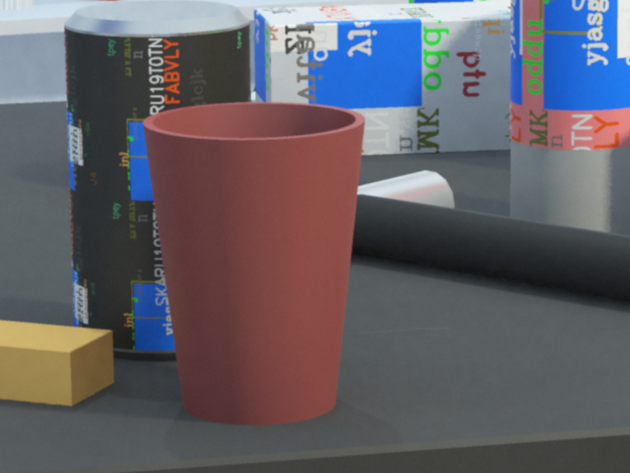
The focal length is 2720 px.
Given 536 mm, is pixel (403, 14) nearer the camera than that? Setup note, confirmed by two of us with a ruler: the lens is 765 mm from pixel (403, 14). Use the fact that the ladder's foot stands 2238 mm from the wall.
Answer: No
